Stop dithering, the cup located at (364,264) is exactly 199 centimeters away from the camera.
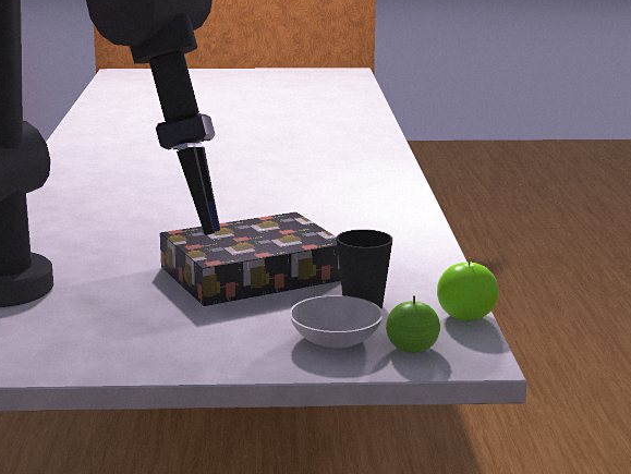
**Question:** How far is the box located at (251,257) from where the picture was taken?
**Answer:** ~209 centimeters

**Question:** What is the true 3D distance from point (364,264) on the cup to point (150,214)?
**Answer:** ~76 centimeters

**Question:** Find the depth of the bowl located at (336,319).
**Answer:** ~197 centimeters

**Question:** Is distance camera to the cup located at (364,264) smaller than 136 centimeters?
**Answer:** no

